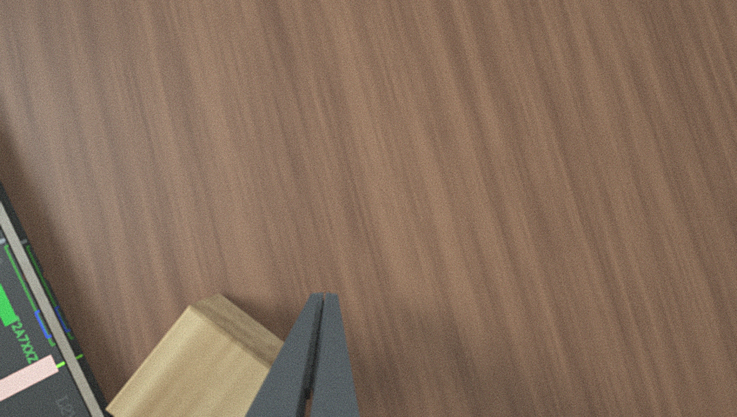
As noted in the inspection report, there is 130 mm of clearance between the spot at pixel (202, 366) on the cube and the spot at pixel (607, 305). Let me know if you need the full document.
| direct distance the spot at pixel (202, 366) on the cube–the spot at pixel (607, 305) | 130 mm |
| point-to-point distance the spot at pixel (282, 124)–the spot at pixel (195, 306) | 64 mm |
